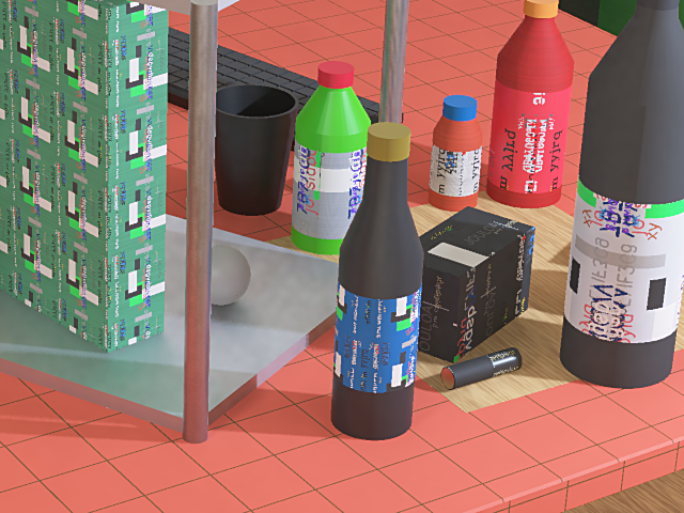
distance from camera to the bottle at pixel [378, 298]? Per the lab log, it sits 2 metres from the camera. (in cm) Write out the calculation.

Distance ~ 200.0 cm, as given
So the depth is 200.0 cm.
